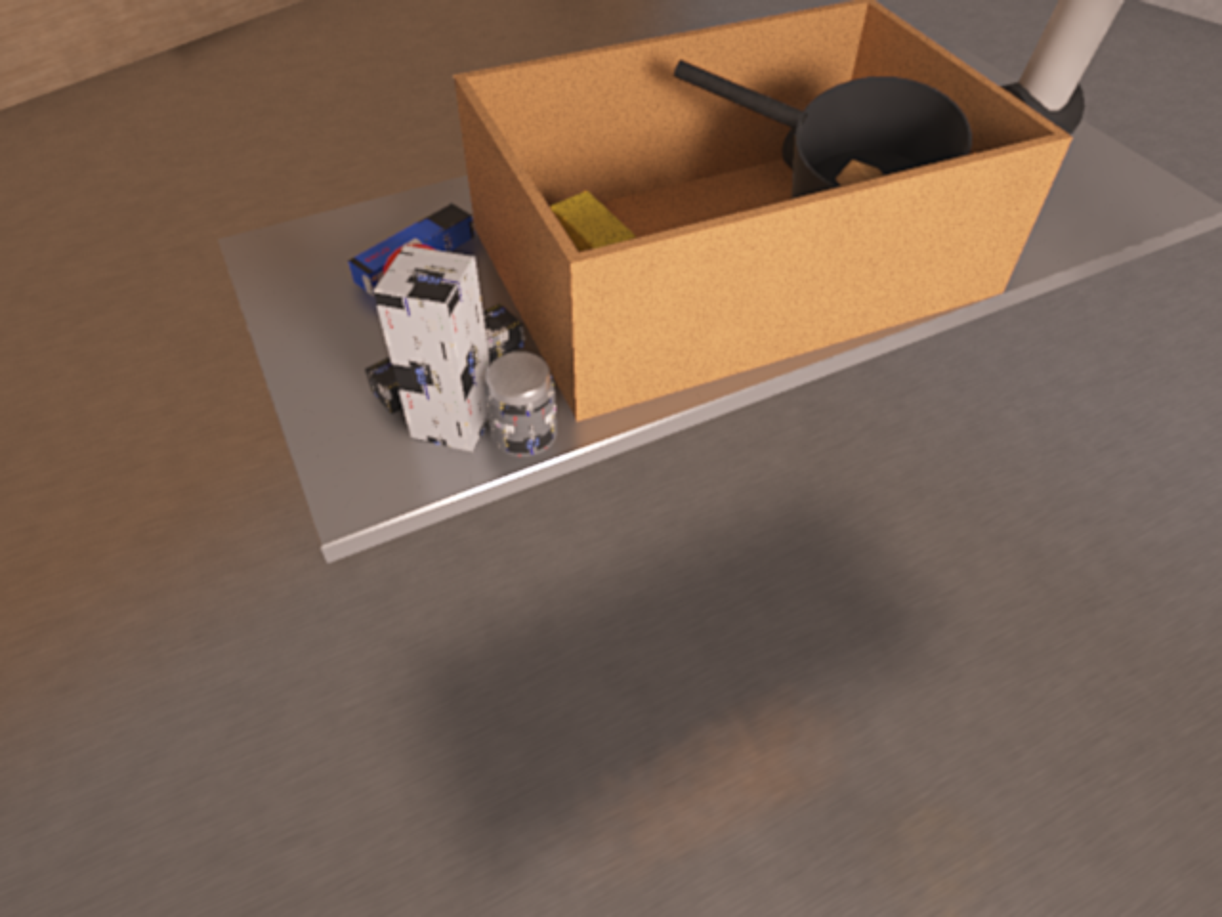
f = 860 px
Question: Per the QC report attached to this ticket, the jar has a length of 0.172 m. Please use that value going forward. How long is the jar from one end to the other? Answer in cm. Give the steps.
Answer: True span: about 17.2 cm (as stated)
So the length is 17.2 cm.
